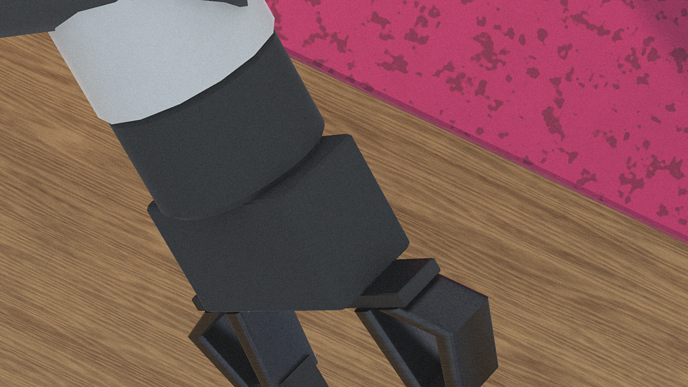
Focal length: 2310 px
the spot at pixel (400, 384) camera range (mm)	1955
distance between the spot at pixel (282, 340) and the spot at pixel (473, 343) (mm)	102
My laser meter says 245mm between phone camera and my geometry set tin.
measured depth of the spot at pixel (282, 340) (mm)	857
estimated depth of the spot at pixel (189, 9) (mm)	751
